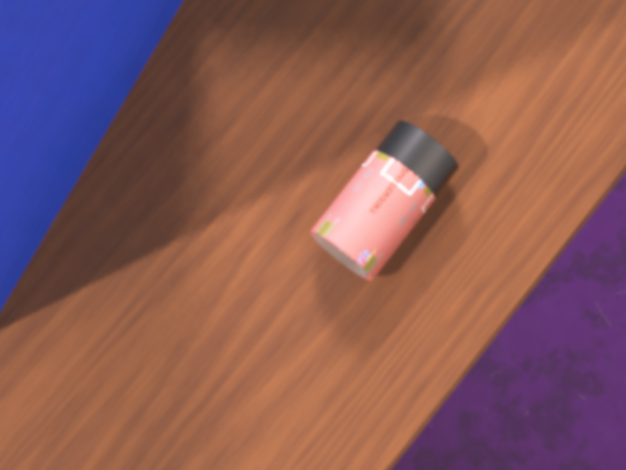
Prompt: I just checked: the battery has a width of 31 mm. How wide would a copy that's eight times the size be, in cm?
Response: 24.8 cm

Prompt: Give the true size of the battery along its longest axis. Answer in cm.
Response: Around 6.4 cm

